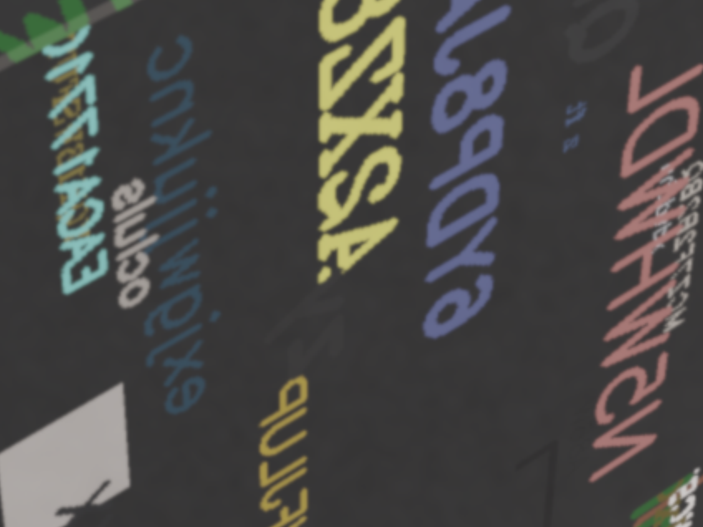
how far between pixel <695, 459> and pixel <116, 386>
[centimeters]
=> 12.1
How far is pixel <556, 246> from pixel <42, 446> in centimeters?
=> 7.2
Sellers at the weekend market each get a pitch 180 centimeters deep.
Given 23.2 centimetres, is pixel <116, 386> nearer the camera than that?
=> No
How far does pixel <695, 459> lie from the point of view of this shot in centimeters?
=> 39.8
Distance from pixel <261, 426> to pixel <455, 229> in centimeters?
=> 3
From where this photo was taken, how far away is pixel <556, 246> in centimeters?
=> 34
